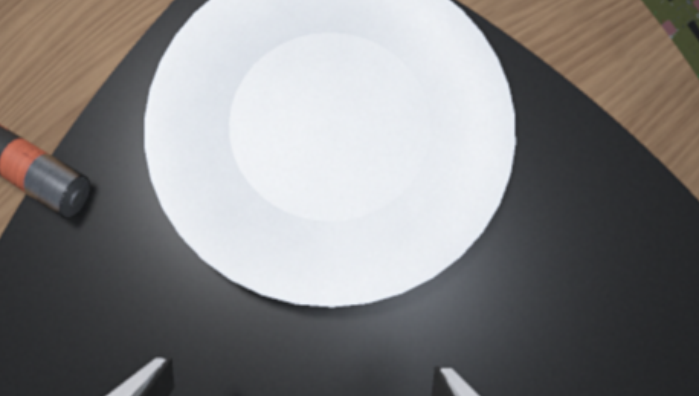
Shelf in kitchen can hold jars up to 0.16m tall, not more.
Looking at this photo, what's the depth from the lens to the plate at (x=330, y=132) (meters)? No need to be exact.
Roughly 0.2m.
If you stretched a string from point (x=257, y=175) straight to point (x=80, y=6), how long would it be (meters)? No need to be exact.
About 0.14m apart.
